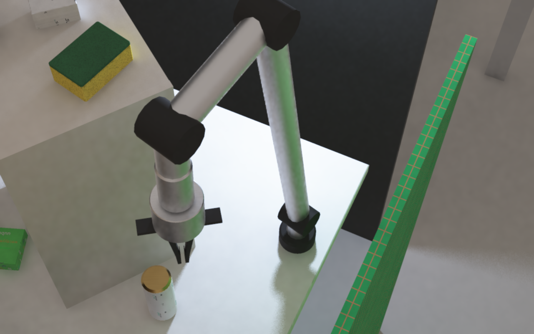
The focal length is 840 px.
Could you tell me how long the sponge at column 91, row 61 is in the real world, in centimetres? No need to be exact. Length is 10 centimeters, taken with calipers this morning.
10
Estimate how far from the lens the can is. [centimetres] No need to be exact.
133
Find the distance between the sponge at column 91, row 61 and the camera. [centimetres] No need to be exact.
109
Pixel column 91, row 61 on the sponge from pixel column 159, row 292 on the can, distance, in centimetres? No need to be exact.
42
